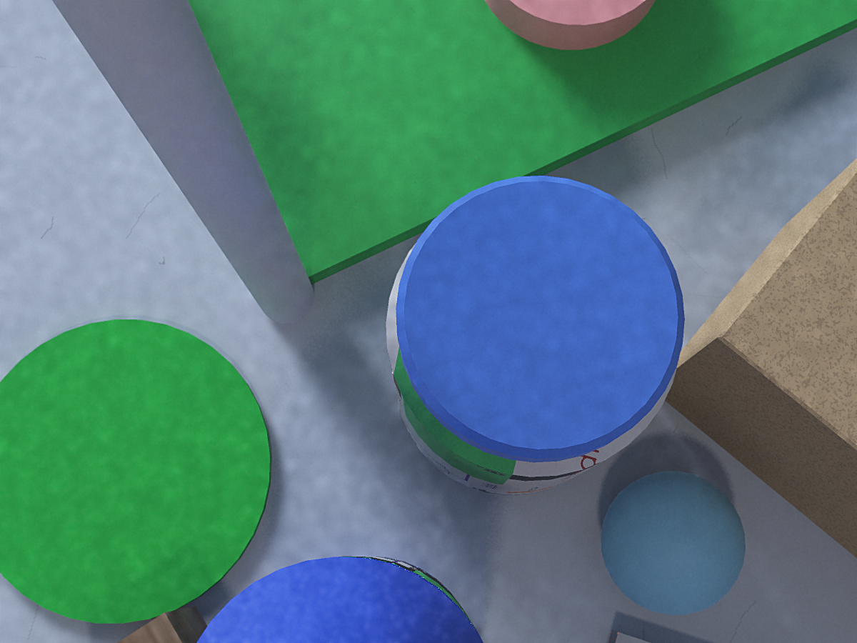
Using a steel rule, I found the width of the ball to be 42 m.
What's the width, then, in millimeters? It looks closer to 42 mm, so I'd double-check that 42 m.
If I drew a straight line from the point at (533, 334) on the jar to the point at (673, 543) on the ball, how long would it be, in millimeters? 96 mm.
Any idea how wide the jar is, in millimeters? 73 mm.
